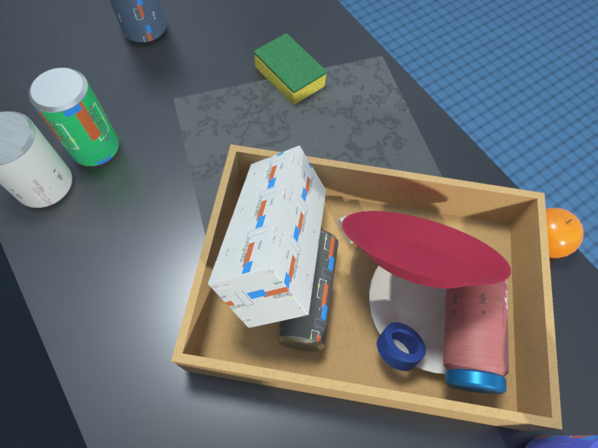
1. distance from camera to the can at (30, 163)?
About 525 mm.
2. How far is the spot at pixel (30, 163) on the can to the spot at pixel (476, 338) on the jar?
About 522 mm.
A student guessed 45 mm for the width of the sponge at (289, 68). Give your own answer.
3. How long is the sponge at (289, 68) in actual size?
About 104 mm.
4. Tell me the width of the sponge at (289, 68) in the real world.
About 69 mm.
